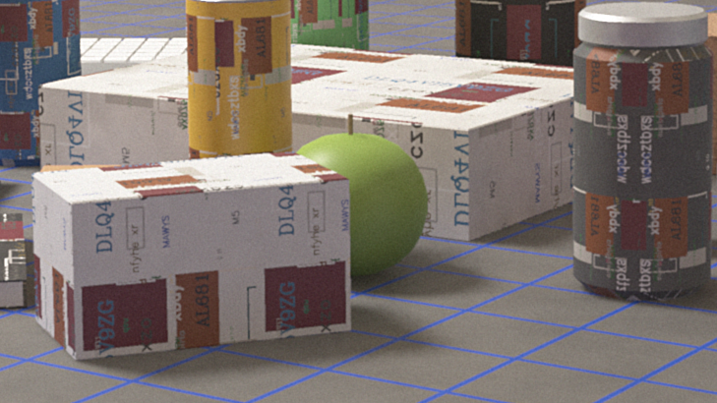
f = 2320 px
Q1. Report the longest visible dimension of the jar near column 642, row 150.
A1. ~13.6 cm.

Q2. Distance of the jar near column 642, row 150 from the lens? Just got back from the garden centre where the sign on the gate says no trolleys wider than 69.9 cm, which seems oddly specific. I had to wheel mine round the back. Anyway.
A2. ~105.2 cm.

